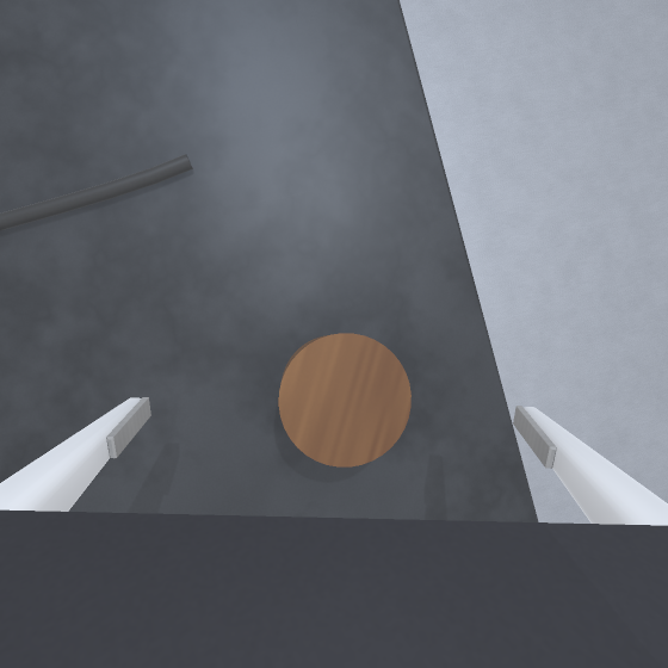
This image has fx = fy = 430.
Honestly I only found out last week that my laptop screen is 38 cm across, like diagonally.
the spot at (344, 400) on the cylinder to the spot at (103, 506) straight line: 11.9 cm
